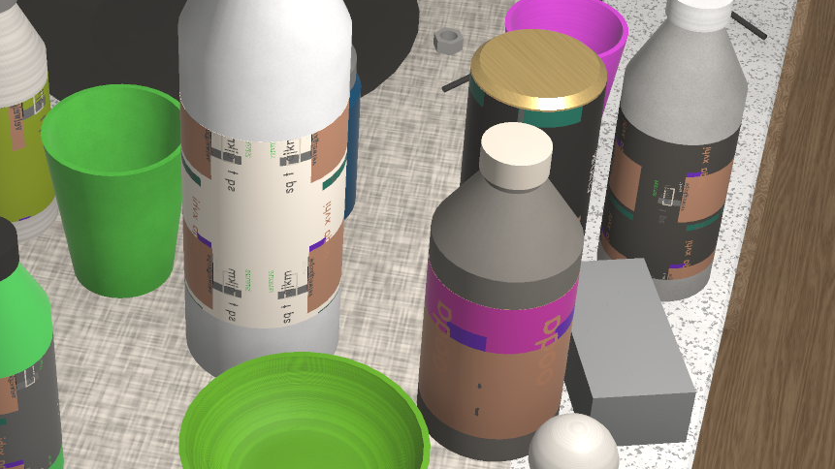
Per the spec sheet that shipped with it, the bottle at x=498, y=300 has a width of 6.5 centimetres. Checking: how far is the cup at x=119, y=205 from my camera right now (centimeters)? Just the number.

86.4

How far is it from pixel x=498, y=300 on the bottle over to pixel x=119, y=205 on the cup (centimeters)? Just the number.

20

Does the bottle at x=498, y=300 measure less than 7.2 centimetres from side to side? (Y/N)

Y

